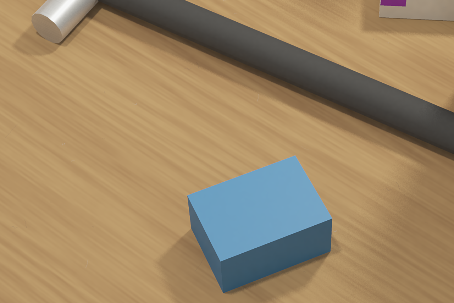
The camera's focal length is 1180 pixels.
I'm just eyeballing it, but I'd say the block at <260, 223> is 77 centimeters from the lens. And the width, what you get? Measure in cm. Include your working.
Distance from the camera ≈ 70.3 cm
Endpoints: (200, 246), (320, 199)
Apparent size = √((320 − 200)² + (246 − 199)²) = 129 px
Real size = distance from the camera × apparent size / focal length = 70.3 × 129 / 1180 = 7.7 cm
